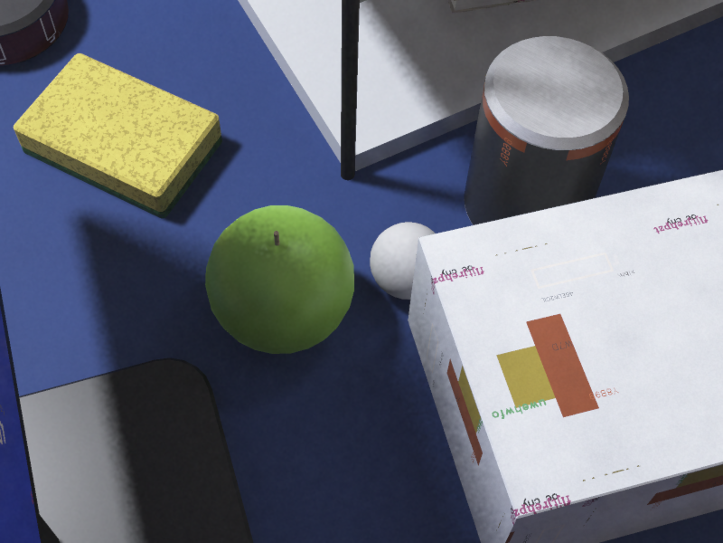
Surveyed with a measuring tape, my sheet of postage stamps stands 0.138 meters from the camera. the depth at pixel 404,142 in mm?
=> 655 millimeters
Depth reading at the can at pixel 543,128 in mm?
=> 534 millimeters
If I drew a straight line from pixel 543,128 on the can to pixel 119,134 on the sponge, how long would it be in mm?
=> 252 millimeters
